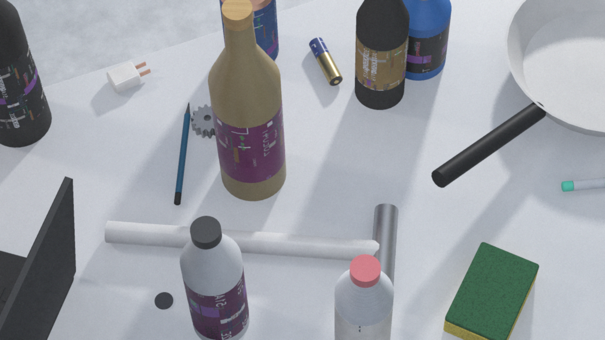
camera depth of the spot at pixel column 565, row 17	161cm
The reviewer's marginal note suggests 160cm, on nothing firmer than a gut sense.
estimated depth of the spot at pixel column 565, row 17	161cm
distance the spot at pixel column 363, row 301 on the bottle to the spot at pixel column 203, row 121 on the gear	37cm
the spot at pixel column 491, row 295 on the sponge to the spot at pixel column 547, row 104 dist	28cm
